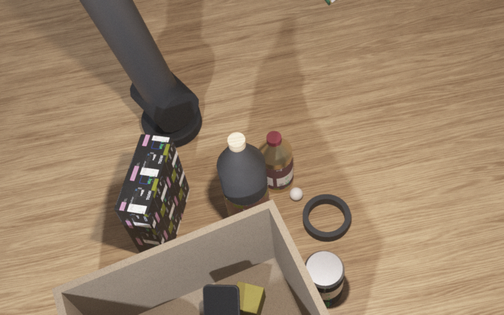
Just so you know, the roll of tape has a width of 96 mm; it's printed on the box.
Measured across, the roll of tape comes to 96 mm.
